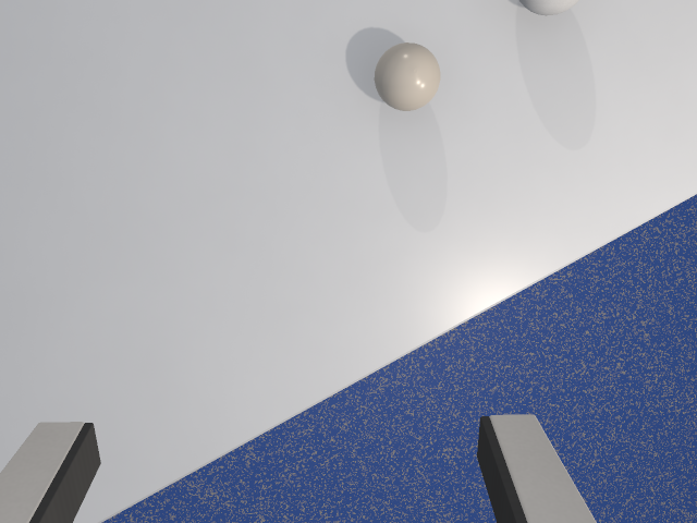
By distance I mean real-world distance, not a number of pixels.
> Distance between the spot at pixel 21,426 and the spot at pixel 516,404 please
0.911 m
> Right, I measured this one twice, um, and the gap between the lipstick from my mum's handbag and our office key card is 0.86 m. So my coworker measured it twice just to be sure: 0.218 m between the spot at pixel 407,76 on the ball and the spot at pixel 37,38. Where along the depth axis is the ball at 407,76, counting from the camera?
0.382 m
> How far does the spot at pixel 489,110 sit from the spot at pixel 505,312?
0.755 m
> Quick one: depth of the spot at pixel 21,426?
0.406 m
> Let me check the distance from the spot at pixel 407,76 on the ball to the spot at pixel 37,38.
0.218 m
